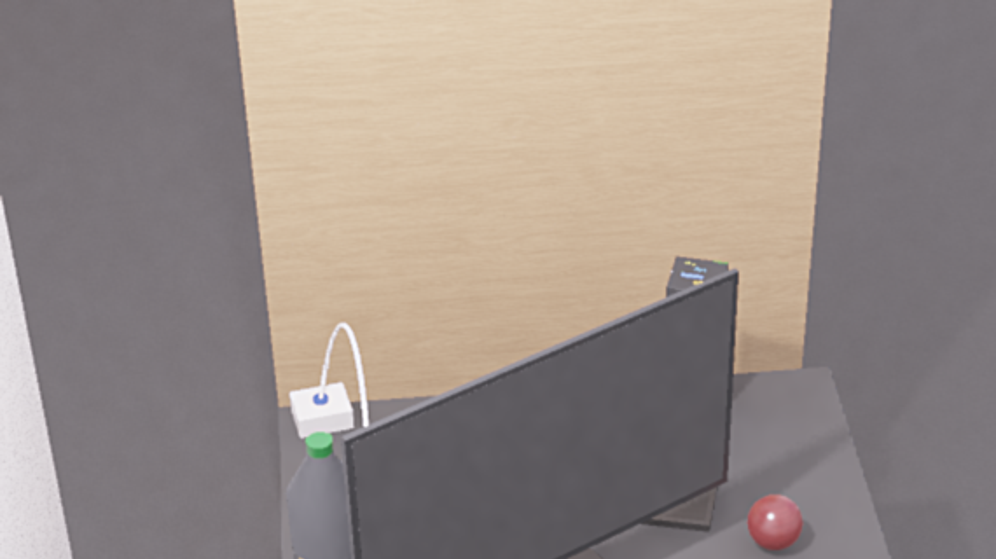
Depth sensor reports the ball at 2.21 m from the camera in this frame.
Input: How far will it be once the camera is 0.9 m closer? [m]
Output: It works out to 1.31 m.
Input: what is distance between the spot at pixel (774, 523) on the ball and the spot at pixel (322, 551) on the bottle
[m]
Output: Straight line: 0.45 m.
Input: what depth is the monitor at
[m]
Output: The camera is 2.05 m from the monitor.
